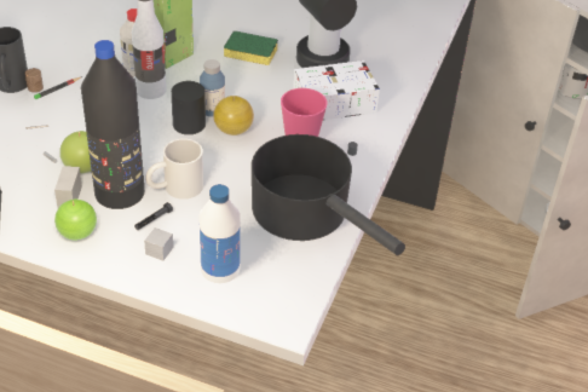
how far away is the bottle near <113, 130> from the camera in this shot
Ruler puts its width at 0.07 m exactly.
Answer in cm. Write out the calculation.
True size ~ 7.0 cm (your figure)
Edges: (86, 126), (138, 122)
Apparent size = sqrt((138 - 86)**2 + (126 - 122)**2) = 52 px
Focal length ~ 940 px
Distance = focal length * true size / apparent size = 940 * 7.0 / 52 = 126.5 cm
